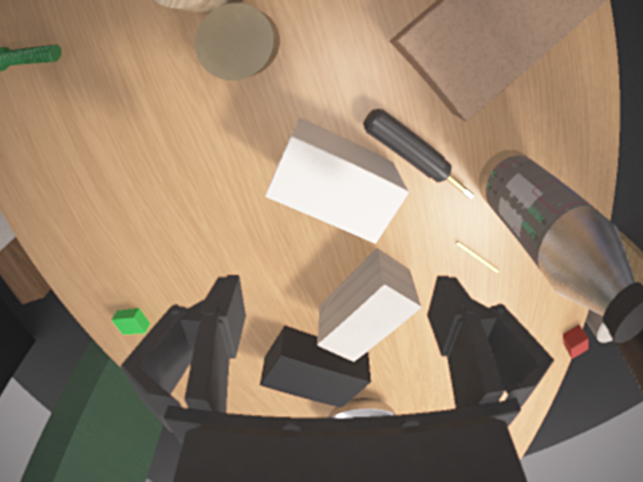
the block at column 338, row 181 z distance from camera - 198mm
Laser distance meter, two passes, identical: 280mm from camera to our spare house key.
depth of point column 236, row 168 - 254mm
